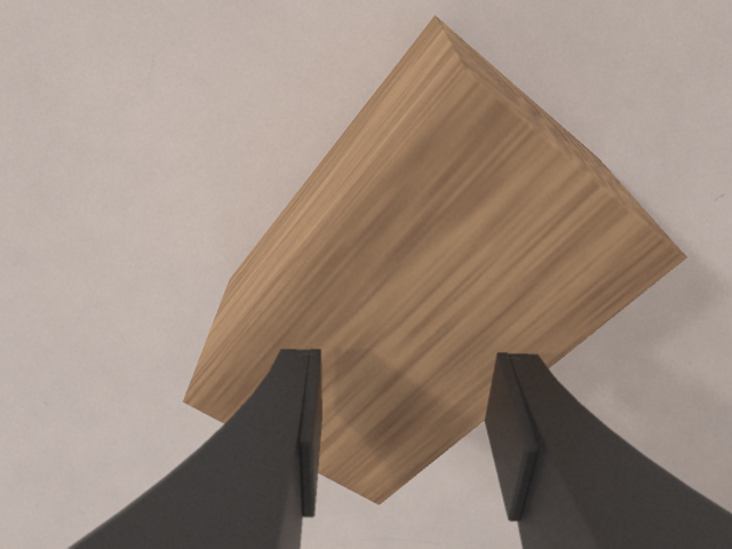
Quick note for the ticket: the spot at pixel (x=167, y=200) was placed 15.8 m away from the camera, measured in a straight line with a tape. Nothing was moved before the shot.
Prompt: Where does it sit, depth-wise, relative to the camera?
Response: That 15.8 m doesn't fit this picture. I'd estimate 15.8 centimetres.

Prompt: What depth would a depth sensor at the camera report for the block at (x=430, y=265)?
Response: 10.9 centimetres

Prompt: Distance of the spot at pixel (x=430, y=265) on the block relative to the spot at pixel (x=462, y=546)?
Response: 16.8 centimetres

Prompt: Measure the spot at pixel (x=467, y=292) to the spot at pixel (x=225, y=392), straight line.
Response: 5.5 centimetres

